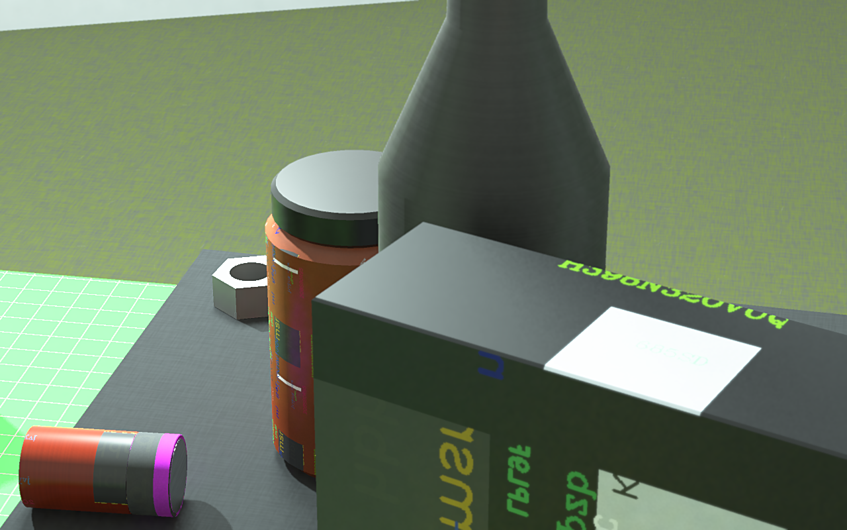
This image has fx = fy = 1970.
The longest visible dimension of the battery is 6.6 centimeters.
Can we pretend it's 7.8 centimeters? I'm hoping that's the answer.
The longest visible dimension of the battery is 6.6 centimeters.
